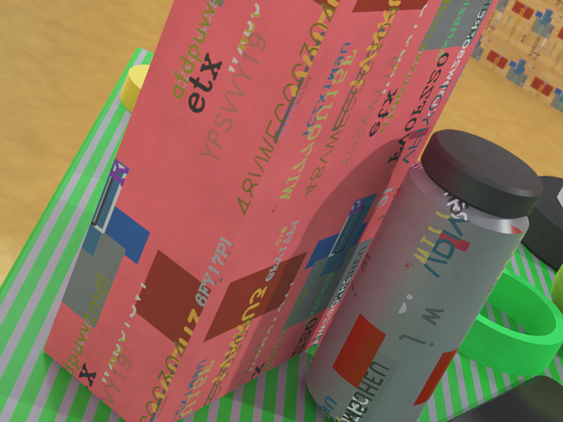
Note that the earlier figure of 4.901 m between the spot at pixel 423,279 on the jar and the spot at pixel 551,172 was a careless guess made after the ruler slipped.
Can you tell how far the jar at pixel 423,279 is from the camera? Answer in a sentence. The jar at pixel 423,279 sits 0.485 m from the camera.
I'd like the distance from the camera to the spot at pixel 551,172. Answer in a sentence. Along the camera's viewing axis, the spot at pixel 551,172 is 3.203 m out.
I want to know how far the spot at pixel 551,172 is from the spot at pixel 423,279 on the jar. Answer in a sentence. Measured point to point, the spot at pixel 423,279 on the jar and the spot at pixel 551,172 are 2.818 m apart.
